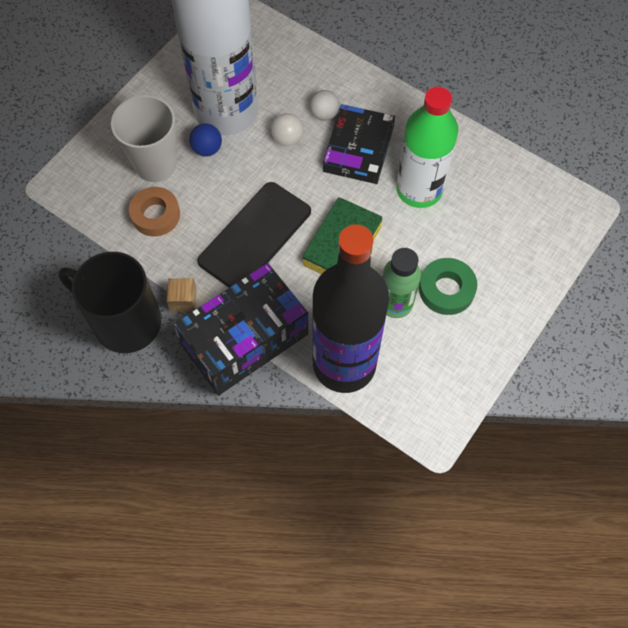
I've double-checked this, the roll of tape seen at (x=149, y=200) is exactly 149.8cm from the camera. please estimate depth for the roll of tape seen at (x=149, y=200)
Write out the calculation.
Distance = 149.8 cm (from the question)
Answer: 149.8 cm
